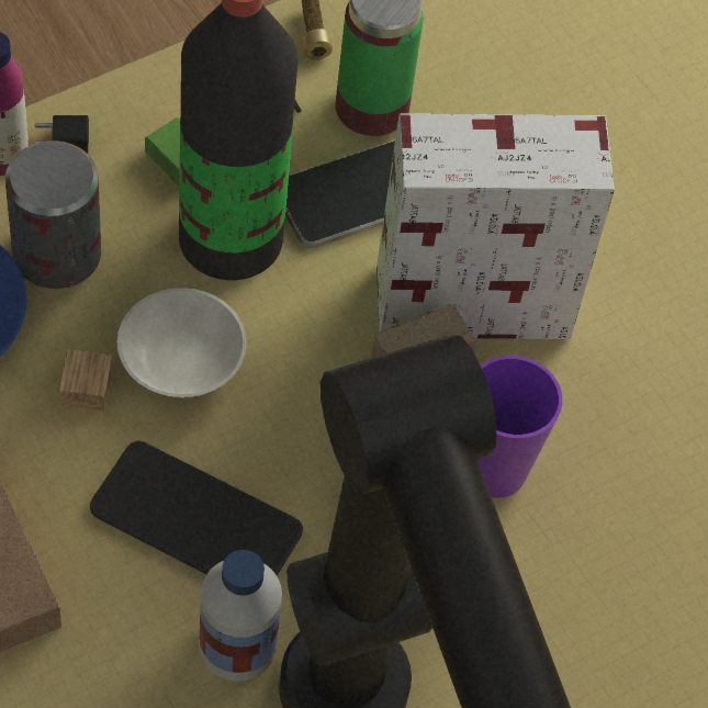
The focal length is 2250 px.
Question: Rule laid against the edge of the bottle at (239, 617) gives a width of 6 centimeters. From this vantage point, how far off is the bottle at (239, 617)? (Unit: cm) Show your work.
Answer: True size ≈ 6.0 cm (given)
Edge pixels: (200, 613), (278, 617)
Size in pixels = sqrt((278 - 200)^2 + (617 - 613)^2) = 78 px
Depth = focal length * true size / size in pixels = 2250 * 6.0 / 78 = 173.1 cm
